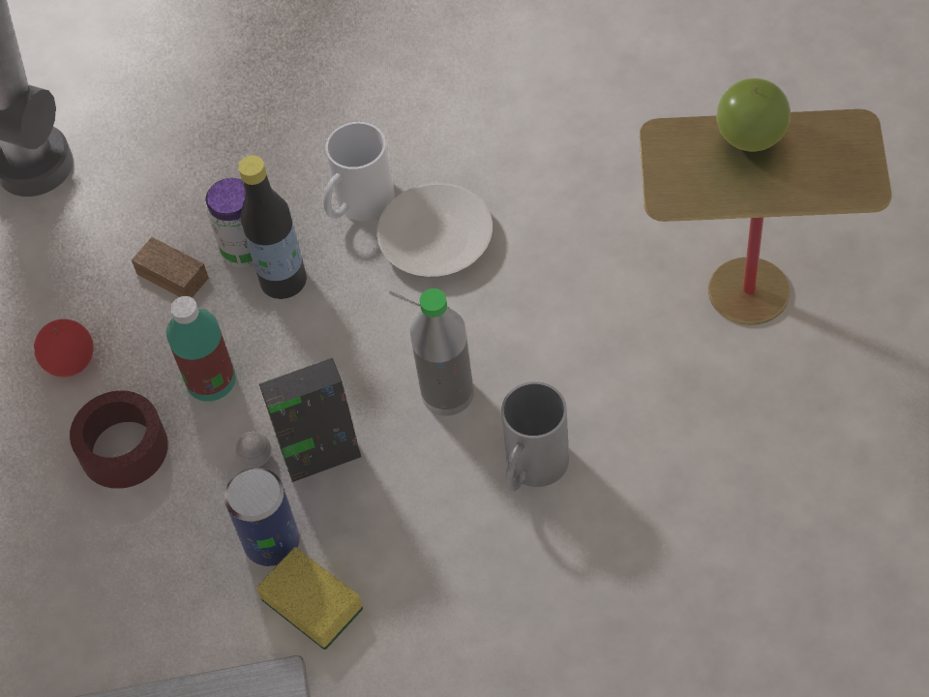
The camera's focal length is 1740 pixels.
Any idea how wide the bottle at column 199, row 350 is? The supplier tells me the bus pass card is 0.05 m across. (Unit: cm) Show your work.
Depth ~ 204.5 cm
Edges: (174, 357), (223, 339)
Size in the image = sqrt((223 - 174)**2 + (357 - 339)**2) = 52 px
True size = depth * size in the image / focal length = 204.5 * 52 / 1740 = 6.1 cm
